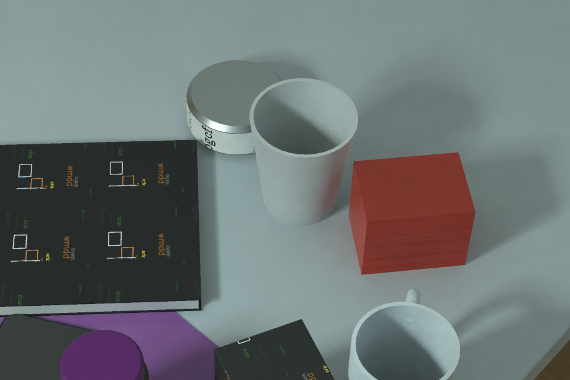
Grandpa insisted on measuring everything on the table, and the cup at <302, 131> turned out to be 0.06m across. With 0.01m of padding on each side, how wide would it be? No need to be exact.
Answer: Going by the figure you gave, it's 0.08m.
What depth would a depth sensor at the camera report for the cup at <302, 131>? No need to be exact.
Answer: The camera is 0.93m from the cup at <302, 131>.
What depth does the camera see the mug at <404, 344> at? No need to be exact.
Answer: 0.82m from the camera.
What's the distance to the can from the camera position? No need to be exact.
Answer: The camera is 0.96m from the can.
